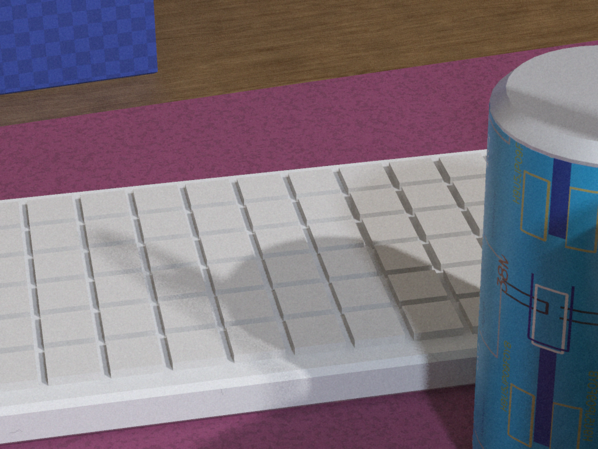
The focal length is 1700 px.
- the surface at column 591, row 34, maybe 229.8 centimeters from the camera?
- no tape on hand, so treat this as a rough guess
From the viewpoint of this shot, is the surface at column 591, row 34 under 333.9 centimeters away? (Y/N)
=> Y
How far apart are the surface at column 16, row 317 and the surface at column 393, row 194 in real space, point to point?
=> around 14.5 centimeters
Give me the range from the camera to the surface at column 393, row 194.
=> around 60.8 centimeters
